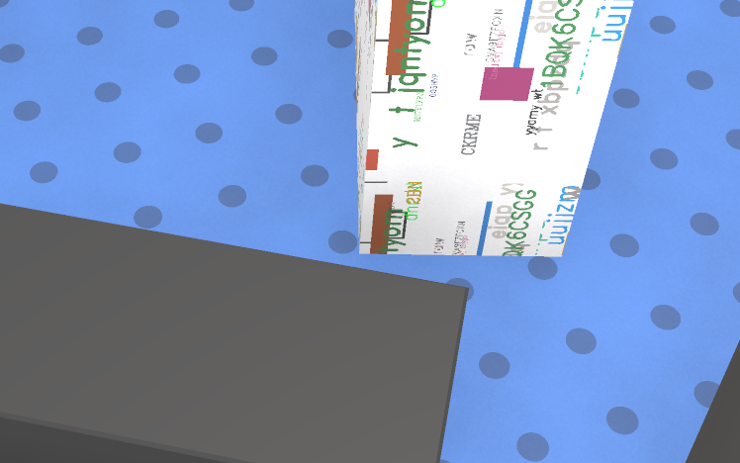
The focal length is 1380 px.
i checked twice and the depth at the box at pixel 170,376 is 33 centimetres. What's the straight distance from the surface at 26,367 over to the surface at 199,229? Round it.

9 centimetres

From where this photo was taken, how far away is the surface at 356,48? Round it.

44 centimetres

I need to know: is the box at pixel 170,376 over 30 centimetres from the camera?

yes

